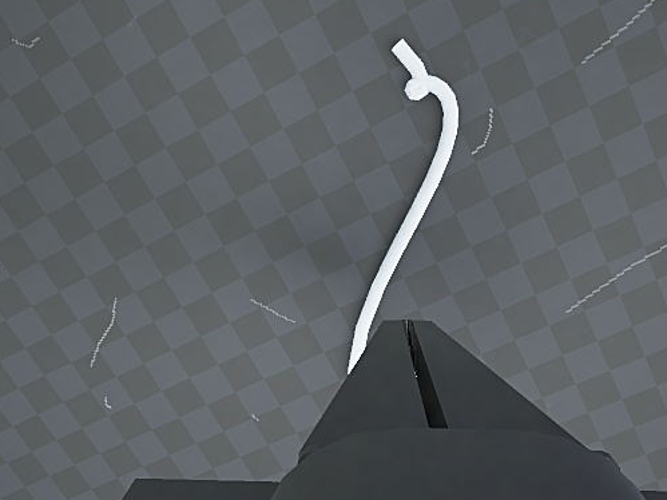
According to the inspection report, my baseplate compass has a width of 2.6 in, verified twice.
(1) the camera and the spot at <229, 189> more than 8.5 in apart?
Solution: no
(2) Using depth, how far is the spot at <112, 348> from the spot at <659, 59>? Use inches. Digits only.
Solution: 8.7
